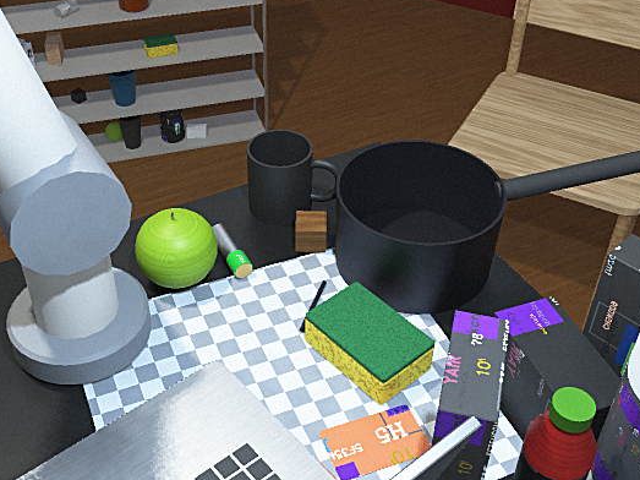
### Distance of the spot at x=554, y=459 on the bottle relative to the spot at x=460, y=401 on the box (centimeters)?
11 cm

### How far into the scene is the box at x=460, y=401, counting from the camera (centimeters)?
55 cm

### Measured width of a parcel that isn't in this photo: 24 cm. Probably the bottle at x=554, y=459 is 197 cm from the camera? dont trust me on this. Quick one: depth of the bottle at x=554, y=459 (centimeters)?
62 cm

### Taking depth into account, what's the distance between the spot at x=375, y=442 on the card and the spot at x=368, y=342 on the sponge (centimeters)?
9 cm

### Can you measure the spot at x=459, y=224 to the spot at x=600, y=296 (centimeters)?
27 cm

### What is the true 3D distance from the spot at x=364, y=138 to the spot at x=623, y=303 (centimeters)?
209 cm

